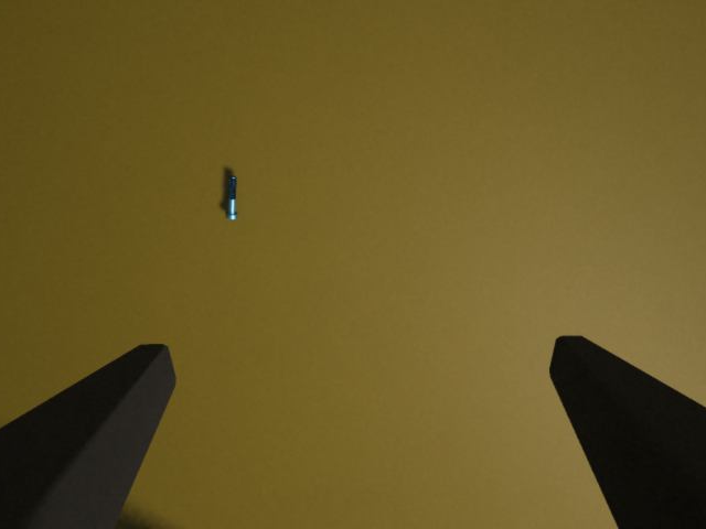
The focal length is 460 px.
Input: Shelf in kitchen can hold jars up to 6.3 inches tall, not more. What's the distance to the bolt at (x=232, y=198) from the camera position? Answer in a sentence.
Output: That's 7.3 inches.
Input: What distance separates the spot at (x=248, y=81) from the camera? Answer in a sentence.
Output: The spot at (x=248, y=81) sits about 6.6 inches away.
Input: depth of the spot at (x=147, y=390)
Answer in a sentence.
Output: It's about 3.1 inches away.
